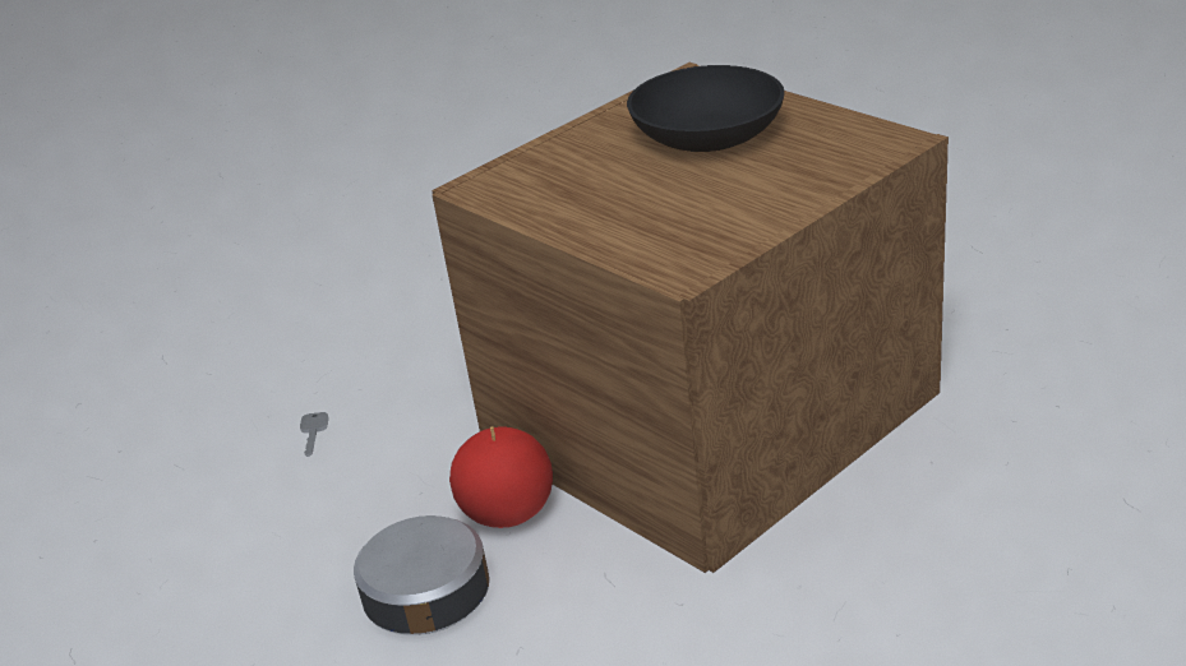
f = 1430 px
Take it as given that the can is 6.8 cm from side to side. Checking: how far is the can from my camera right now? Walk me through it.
Physical span = 6.8 cm (given)
Edges: (359, 590), (485, 559)
Apparent span = √((485 - 359)² + (590 - 559)²) = 130 px
Depth = focal length · physical span / apparent span = 1430 · 6.8 / 130 = 74.8 cm
